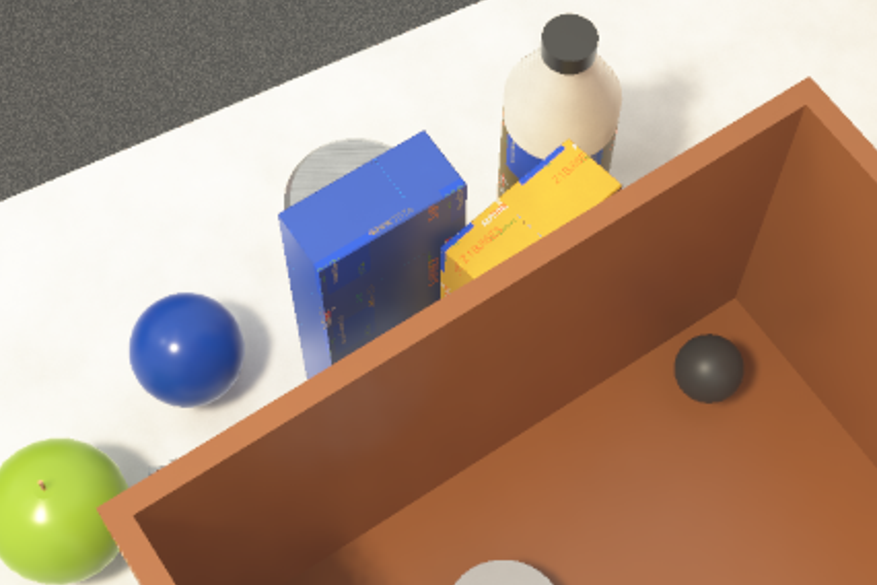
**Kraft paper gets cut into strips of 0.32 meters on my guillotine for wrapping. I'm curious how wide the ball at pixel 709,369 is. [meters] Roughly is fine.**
0.04 meters

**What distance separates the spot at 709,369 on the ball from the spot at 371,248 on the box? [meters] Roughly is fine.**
0.24 meters

